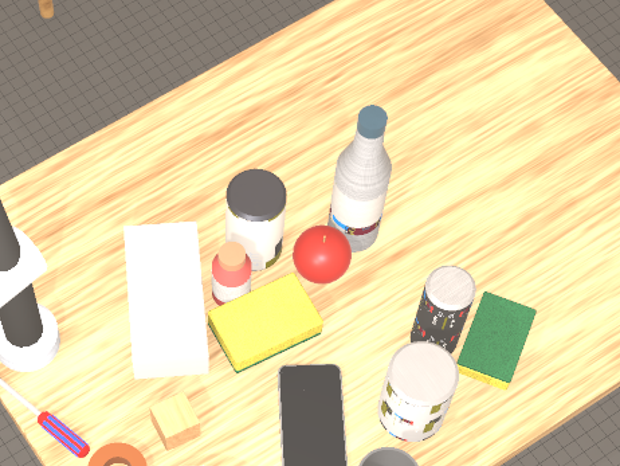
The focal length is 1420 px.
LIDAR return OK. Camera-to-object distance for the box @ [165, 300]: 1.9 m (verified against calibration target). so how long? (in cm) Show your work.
Distance: about 190.0 cm (your figure)
Endpoints: (160, 224), (171, 375)
Size in the image = sqrt((171 - 160)^2 + (375 - 224)^2) = 151 px
Physical size = distance * size in the image / focal length = 190.0 * 151 / 1420 = 20.2 cm
